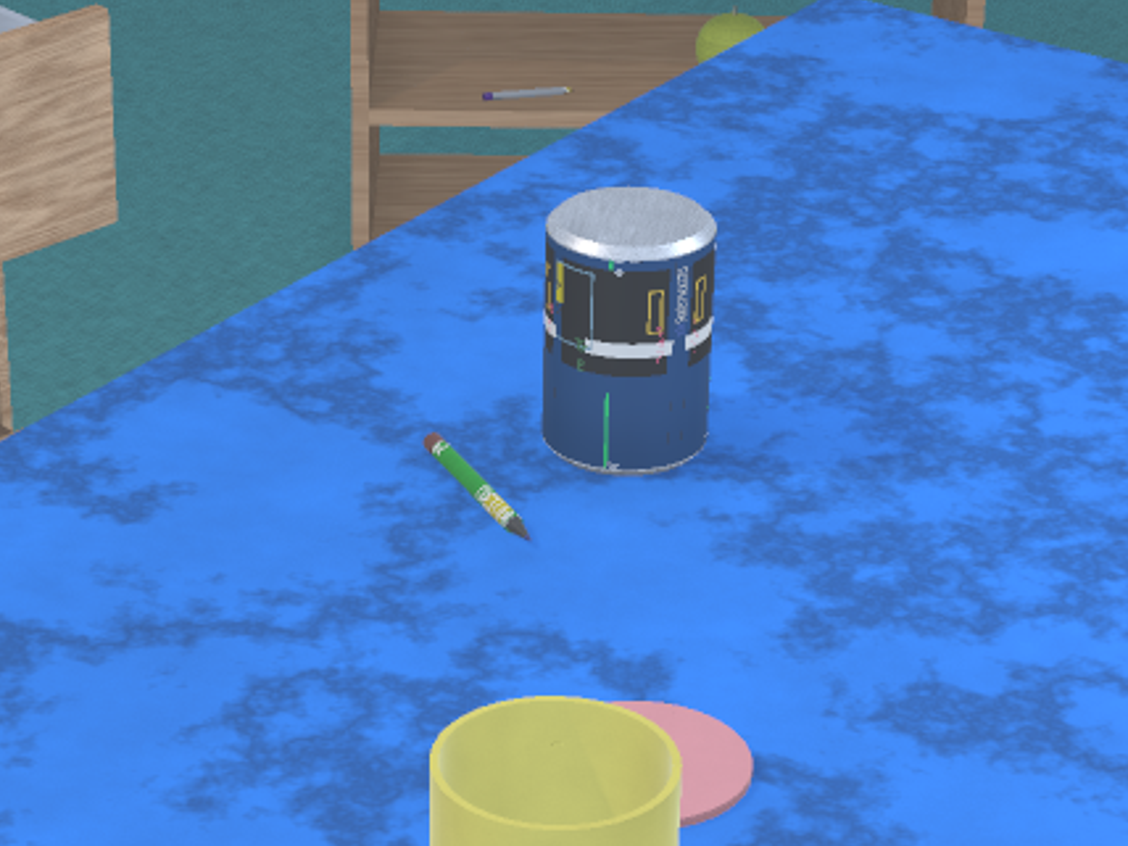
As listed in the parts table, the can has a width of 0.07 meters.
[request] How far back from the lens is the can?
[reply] ~1.5 meters
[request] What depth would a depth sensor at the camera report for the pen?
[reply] ~1.51 meters
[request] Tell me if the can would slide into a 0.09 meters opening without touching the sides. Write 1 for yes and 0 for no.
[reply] 1
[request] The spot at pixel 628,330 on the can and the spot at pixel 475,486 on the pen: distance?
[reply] ~0.09 meters
